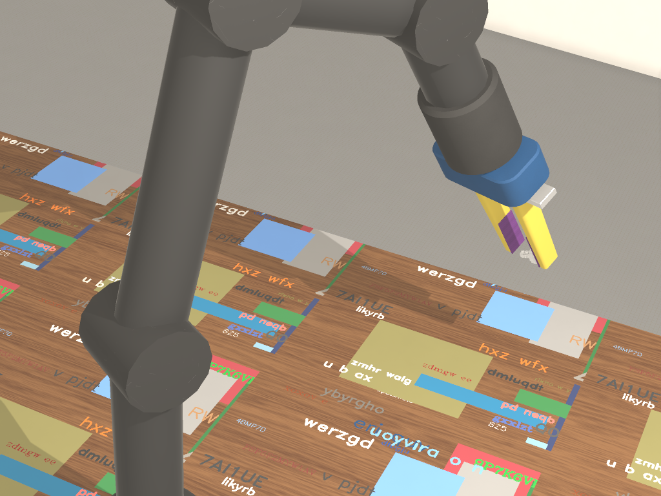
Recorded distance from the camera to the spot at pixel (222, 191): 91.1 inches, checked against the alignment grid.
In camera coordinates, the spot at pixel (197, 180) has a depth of 20.2 inches.
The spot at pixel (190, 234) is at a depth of 20.7 inches.
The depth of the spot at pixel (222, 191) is 91.1 inches.
